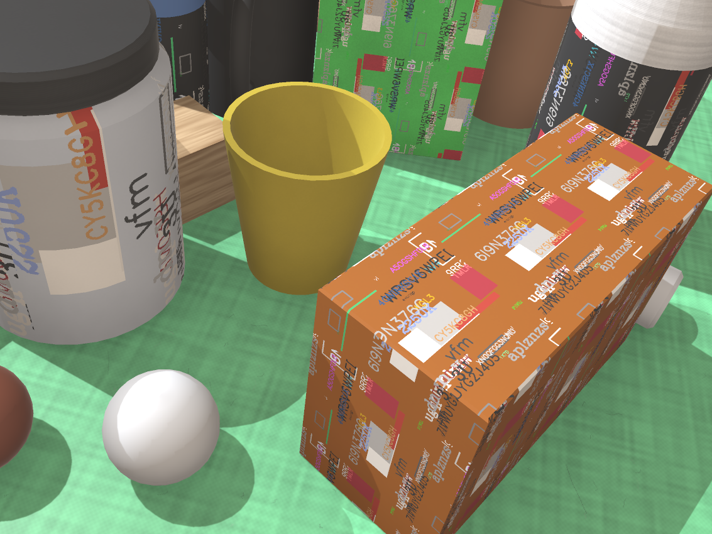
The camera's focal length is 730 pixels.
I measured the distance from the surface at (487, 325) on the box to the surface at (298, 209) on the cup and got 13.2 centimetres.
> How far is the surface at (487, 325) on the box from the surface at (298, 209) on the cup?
13.2 centimetres.
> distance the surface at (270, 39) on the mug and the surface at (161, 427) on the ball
28.8 centimetres.
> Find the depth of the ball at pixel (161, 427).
29.4 centimetres.
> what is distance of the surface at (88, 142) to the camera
28.7 centimetres.
